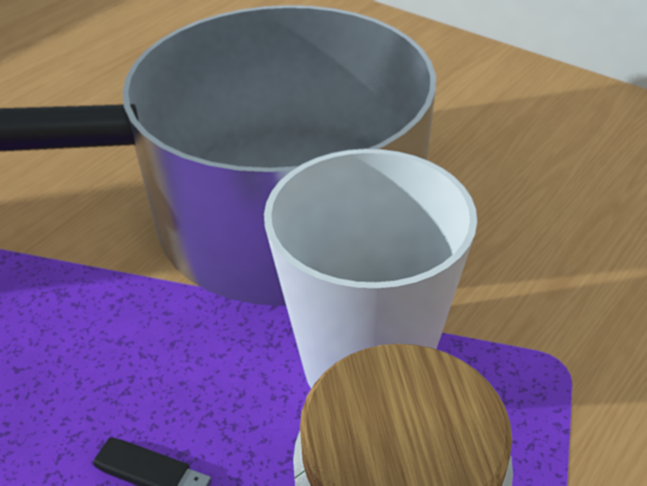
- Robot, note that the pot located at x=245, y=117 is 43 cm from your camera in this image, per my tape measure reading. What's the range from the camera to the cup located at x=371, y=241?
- The camera is 31.5 cm from the cup located at x=371, y=241.
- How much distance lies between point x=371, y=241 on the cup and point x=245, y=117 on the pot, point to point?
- It comes to 14.7 cm.
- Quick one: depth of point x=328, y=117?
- 43.1 cm.
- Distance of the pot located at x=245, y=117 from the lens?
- 43 cm.
